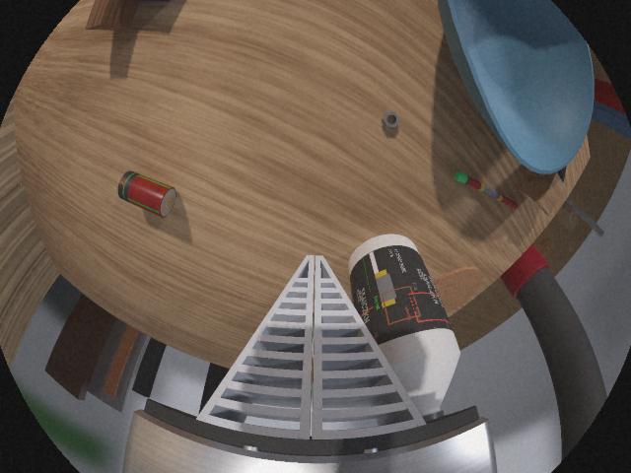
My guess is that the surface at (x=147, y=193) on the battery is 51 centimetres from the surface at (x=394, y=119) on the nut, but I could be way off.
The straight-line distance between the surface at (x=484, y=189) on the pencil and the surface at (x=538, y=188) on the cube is 6 centimetres.
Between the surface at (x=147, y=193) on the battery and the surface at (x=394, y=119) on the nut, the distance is 18 centimetres.
